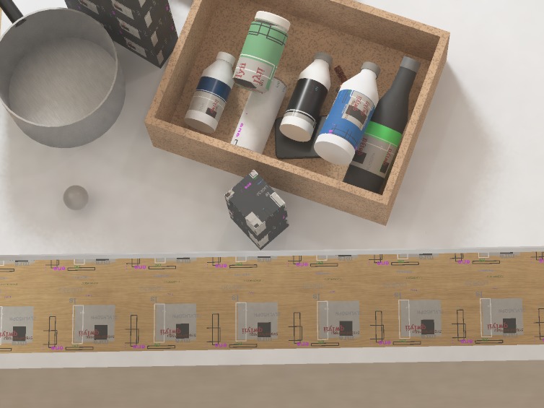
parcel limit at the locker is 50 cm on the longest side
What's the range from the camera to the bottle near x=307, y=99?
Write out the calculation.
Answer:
True span ≈ 15.4 cm
Edge pixels: (292, 139), (325, 52)
Apparent span = √((325 − 292)² + (139 − 52)²) = 93 px
Focal length ≈ 1670 px
Depth = focal length × true span ÷ apparent span = 1670 × 15.4 ÷ 93 = 276.5 cm
